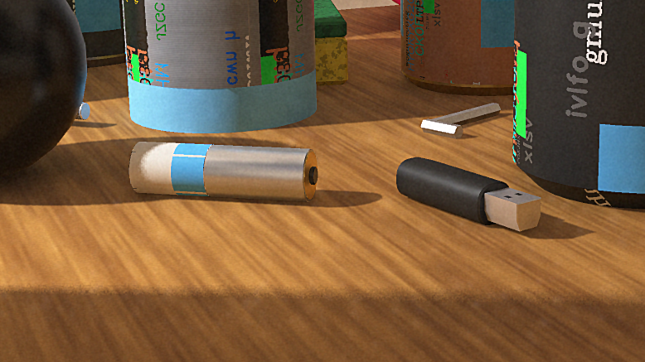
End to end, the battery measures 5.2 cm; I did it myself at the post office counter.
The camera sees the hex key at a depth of 42.8 cm.
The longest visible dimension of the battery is 5.2 cm.
